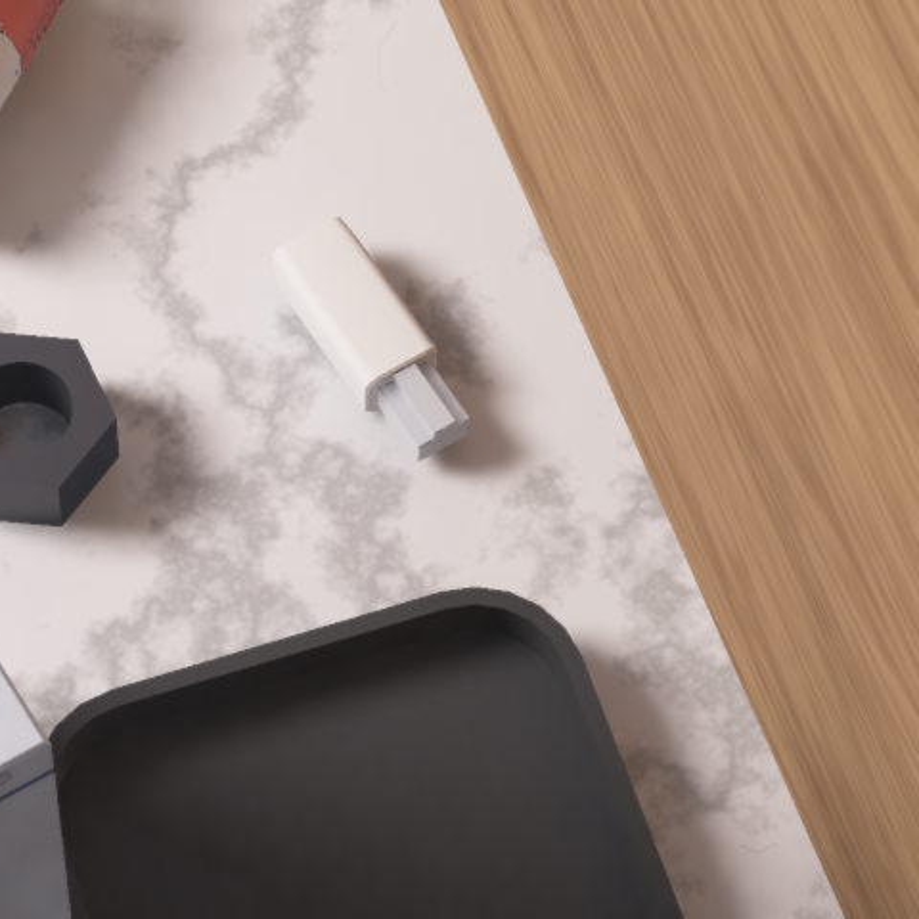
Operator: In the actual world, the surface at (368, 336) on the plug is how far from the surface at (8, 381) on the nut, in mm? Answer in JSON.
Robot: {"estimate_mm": 70}
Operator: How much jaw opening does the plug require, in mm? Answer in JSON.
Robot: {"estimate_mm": 18}
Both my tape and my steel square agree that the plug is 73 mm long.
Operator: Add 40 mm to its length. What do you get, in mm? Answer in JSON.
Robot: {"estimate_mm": 113}
